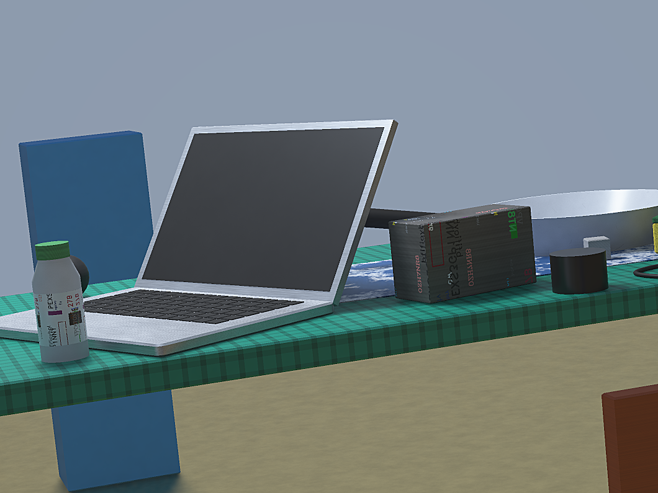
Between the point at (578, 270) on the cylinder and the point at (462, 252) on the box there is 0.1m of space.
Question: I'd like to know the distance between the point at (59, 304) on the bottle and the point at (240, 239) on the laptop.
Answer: I get 0.26m.

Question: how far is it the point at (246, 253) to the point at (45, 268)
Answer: I get 0.25m.

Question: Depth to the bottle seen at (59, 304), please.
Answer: It's 1.33m away.

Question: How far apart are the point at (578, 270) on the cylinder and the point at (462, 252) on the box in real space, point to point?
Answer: Straight line: 0.1m.

